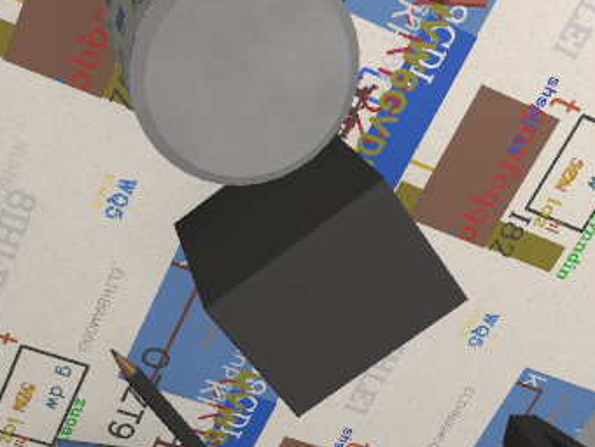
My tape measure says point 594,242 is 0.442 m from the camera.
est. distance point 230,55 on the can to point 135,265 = 0.172 m
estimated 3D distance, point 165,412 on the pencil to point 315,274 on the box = 0.139 m
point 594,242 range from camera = 0.442 m
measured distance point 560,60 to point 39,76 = 0.228 m
